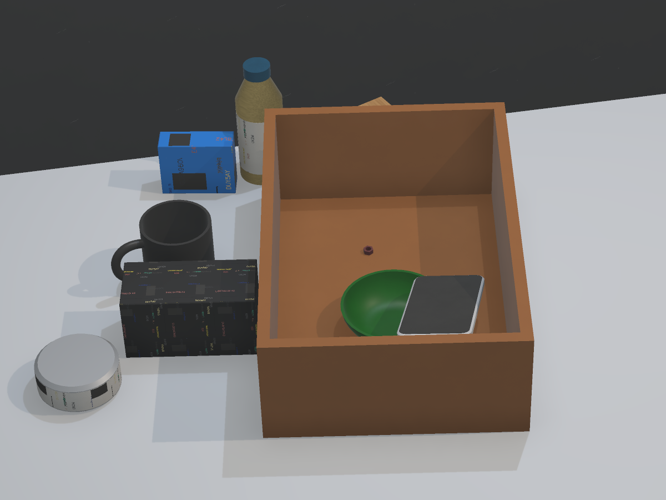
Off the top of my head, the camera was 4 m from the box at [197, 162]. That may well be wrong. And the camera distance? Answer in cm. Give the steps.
Physical size ≈ 8.5 cm
Opposite edges: (159, 162), (235, 162)
Size in pixels = 235 - 159 = 76 px
Focal length ≈ 1960 px
Depth = focal length * physical size / size in pixels = 1960 * 8.5 / 76 = 219.2 cm
